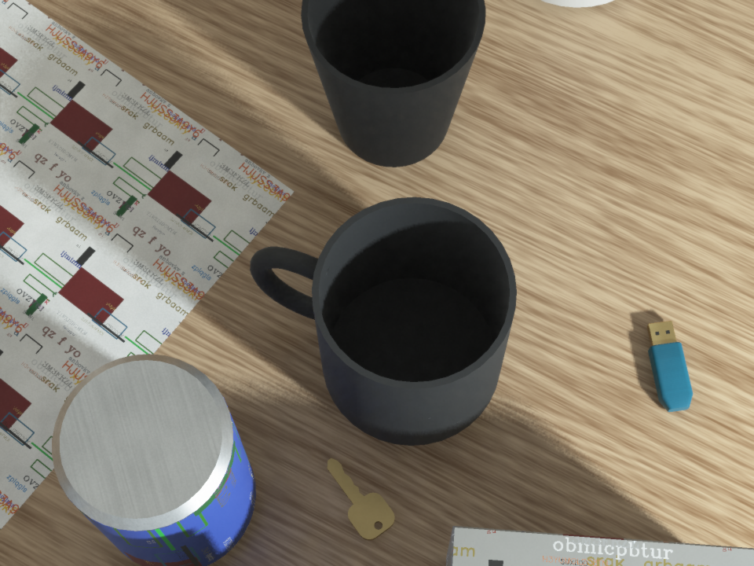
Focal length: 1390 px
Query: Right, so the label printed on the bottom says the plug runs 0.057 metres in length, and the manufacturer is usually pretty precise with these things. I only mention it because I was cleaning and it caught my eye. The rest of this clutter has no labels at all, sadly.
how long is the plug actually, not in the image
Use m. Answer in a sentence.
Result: It's 0.057 metres long.
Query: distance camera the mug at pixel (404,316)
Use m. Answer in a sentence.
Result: The camera is 0.873 metres from the mug at pixel (404,316).
